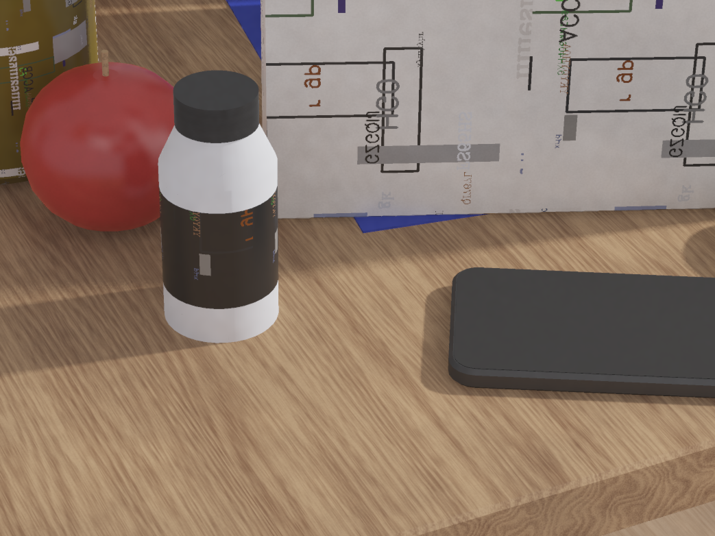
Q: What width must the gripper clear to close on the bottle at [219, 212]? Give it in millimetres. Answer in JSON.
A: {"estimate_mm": 42}
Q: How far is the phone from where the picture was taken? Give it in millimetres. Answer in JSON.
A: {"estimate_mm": 812}
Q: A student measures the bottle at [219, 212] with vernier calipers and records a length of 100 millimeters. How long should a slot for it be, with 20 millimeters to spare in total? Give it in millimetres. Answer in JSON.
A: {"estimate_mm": 120}
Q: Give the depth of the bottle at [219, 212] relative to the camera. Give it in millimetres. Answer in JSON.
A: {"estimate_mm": 780}
